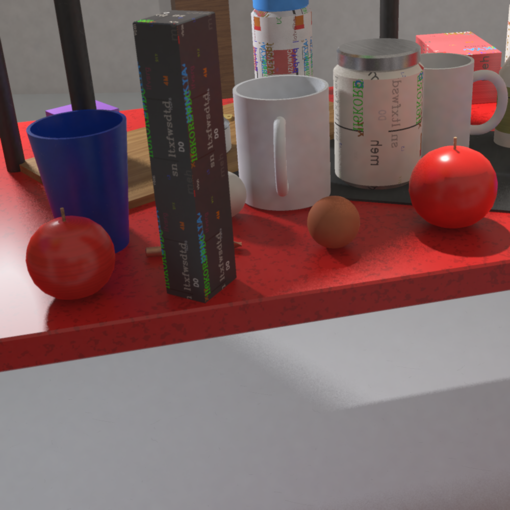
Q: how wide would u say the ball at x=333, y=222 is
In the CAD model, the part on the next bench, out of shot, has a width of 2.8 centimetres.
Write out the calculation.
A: Distance ≈ 63.1 cm
Endpoints: (307, 222), (359, 222)
Span in the image = 359 - 307 = 52 px
Focal length ≈ 790 px
Physical span = distance · span in the image / focal length = 63.1 · 52 / 790 = 4.2 cm
